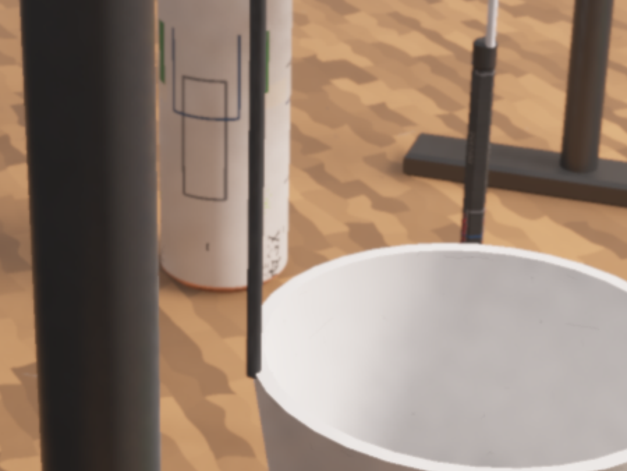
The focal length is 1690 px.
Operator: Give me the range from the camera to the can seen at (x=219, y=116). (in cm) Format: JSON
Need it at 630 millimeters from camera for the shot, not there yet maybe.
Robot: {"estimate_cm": 65.6}
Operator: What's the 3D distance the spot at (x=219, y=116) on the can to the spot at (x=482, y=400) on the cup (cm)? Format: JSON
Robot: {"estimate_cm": 29.7}
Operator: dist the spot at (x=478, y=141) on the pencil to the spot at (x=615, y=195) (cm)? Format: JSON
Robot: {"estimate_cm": 26.1}
